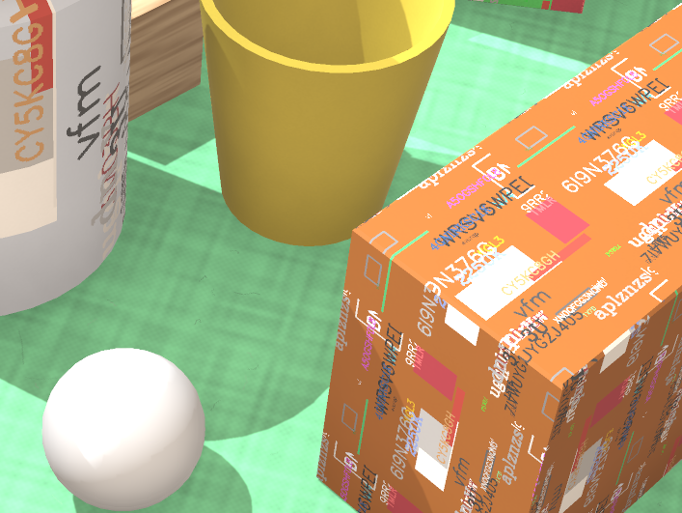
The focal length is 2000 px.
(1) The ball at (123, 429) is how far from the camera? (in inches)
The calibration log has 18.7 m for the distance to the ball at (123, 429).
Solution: It looks closer to 18.7 inches, so I'd double-check that 18.7 m.
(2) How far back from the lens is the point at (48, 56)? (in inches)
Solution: About 18.8 inches.
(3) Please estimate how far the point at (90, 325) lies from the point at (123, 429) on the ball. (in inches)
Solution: I get 2.9 inches.
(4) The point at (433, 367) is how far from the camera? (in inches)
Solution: It's 17.8 inches away.
